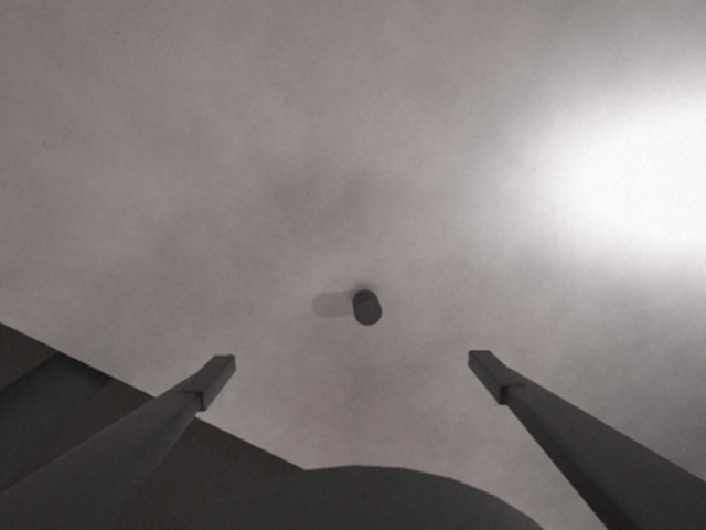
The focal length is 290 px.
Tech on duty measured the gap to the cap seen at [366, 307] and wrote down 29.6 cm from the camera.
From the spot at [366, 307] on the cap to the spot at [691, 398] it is 49.4 cm.
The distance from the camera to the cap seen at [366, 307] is 29.6 cm.
